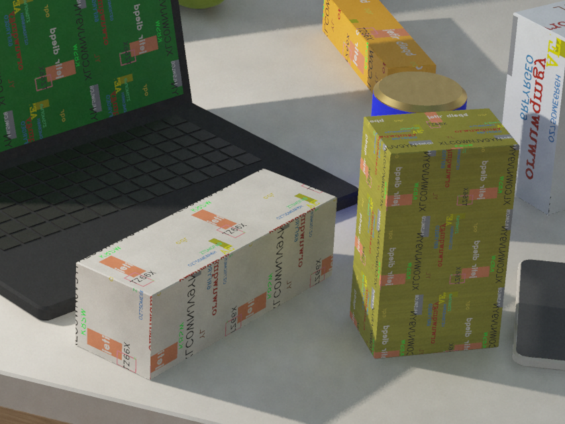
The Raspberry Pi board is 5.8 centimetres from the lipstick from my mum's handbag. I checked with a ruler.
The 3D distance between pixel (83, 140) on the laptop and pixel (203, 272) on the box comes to 34 centimetres.
